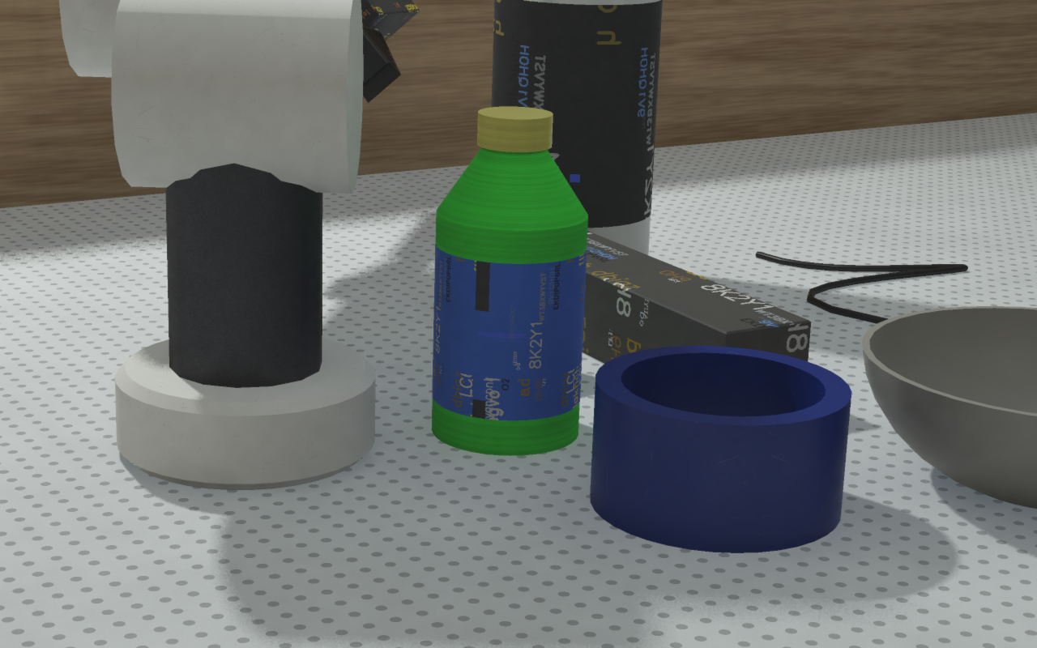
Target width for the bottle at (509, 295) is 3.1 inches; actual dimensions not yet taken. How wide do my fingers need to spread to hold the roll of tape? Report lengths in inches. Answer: 3.6 inches.
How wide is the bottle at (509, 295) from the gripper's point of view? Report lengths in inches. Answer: 2.4 inches.
